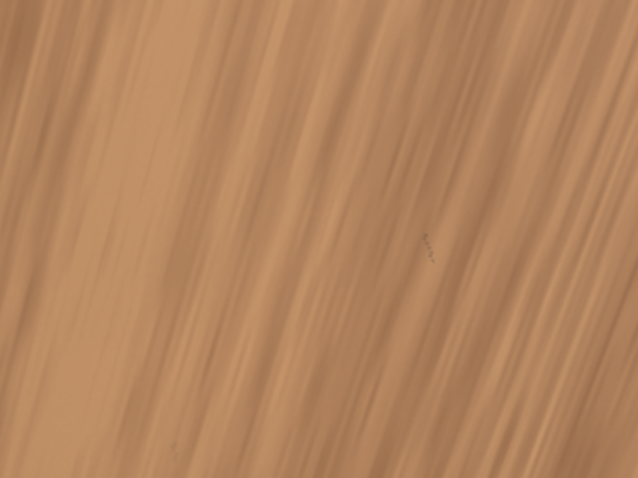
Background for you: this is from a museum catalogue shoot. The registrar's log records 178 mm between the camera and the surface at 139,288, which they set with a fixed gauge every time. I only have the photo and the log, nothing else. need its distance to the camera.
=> 178 mm.
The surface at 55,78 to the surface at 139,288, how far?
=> 30 mm.
